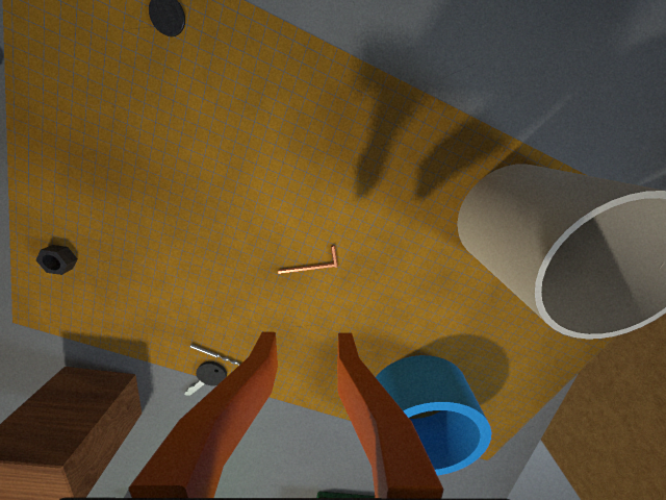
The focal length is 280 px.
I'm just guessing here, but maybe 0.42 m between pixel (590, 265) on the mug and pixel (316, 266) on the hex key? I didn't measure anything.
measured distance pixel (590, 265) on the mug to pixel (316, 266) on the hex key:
0.18 m
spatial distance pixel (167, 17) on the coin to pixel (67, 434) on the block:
0.3 m
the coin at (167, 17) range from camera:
0.16 m
